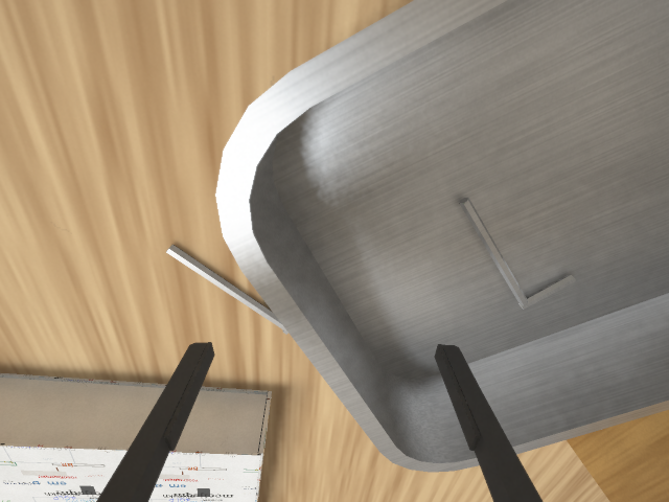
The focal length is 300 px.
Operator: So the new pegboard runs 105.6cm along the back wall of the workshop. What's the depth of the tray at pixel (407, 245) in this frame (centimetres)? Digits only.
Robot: 12.4
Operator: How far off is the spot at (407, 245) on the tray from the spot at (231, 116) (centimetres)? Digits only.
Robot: 8.1
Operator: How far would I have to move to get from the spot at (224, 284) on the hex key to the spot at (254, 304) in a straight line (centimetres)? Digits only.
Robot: 1.6
